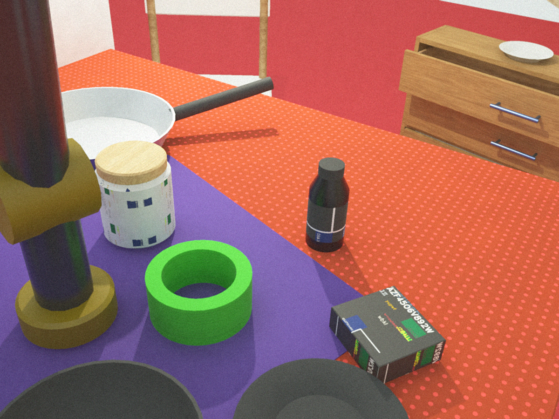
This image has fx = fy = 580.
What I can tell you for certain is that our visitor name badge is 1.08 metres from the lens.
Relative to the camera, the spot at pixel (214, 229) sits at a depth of 0.732 metres.
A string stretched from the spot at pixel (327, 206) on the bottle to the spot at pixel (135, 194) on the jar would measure 0.215 metres.
